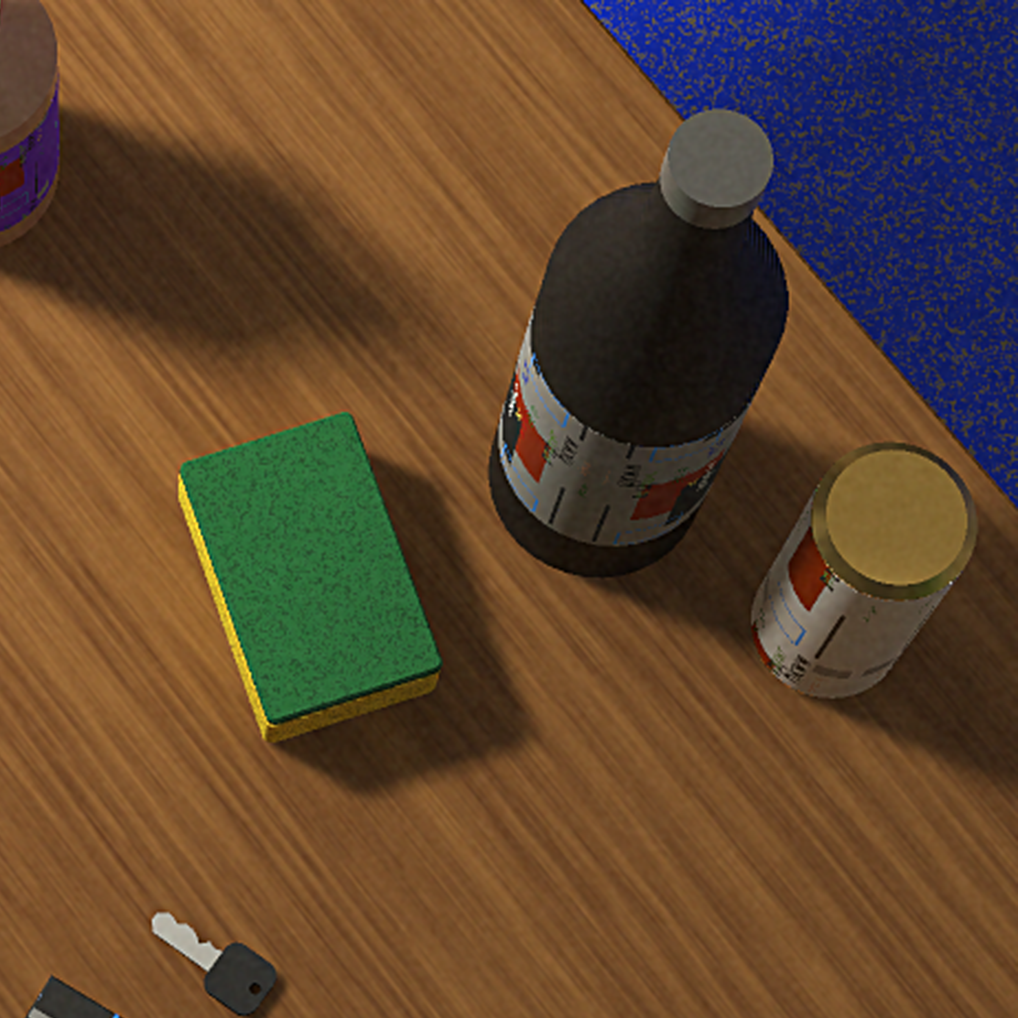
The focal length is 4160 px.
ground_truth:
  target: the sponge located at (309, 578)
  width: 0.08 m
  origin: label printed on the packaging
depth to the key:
1.73 m
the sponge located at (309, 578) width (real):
0.08 m
